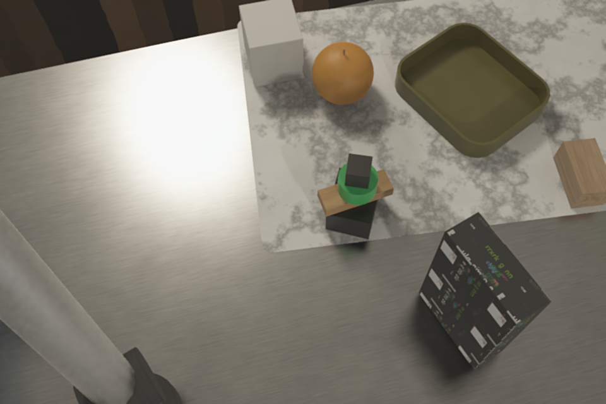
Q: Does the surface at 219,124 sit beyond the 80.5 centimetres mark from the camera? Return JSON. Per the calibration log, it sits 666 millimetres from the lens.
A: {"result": false}
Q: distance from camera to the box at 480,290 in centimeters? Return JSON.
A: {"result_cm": 46}
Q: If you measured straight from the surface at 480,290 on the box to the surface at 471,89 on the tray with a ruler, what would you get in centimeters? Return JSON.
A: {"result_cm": 28.8}
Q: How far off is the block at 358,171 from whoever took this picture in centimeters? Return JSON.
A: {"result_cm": 54.3}
